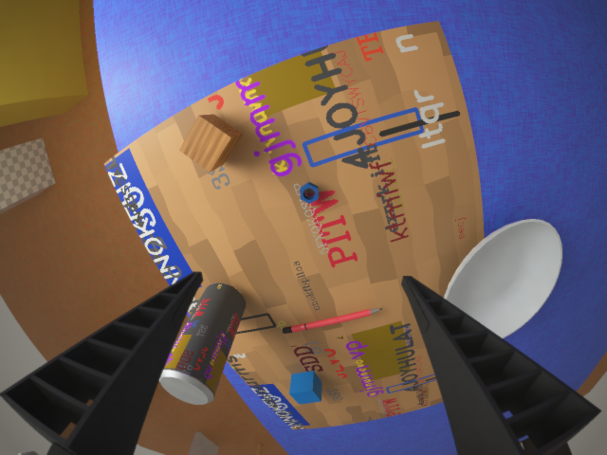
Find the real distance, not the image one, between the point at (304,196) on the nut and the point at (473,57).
approx. 0.213 m
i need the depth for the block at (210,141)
approx. 0.195 m
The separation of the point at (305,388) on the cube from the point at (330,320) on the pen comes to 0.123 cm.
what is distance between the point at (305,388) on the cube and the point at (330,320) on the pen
I think there's been a mix-up: it looks like 0.123 m, not 0.123 cm.
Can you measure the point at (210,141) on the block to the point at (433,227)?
approx. 0.224 m
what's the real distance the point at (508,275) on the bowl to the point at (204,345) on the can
approx. 0.353 m
